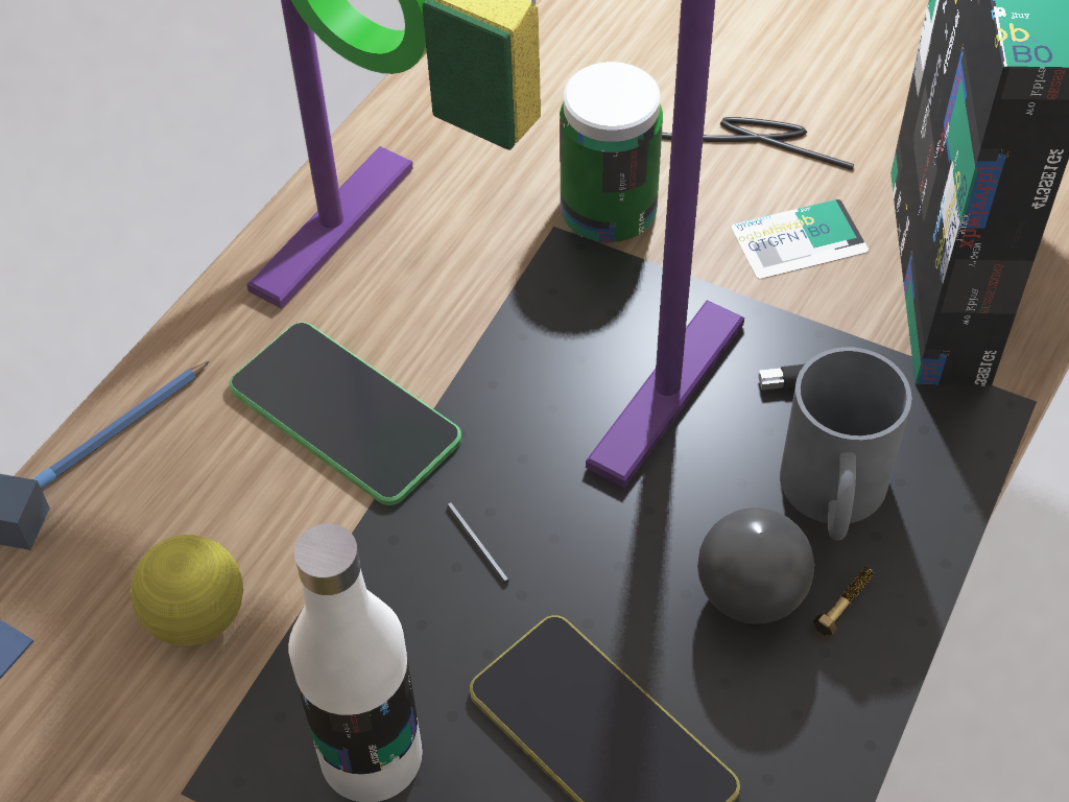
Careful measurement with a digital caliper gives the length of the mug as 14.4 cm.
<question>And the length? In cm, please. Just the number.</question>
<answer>14.4</answer>
